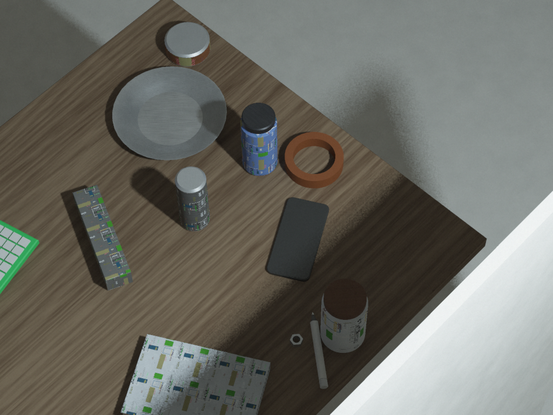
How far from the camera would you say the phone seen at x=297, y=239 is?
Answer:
The phone seen at x=297, y=239 has a depth from the camera of 8.2 feet.
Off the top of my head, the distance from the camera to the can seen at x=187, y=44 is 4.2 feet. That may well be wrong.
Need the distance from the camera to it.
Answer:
The can seen at x=187, y=44 sits 8.8 feet from the camera.
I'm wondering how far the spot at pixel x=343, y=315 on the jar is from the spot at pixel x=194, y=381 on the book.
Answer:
Taking depth into account, the spot at pixel x=194, y=381 on the book and the spot at pixel x=343, y=315 on the jar are 0.9 feet apart.
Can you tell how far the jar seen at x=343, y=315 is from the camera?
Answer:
The jar seen at x=343, y=315 is at a depth of 7.4 feet.
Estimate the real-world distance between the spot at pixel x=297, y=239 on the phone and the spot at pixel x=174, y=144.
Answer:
Straight-line distance, the spot at pixel x=297, y=239 on the phone to the spot at pixel x=174, y=144: 1 foot.
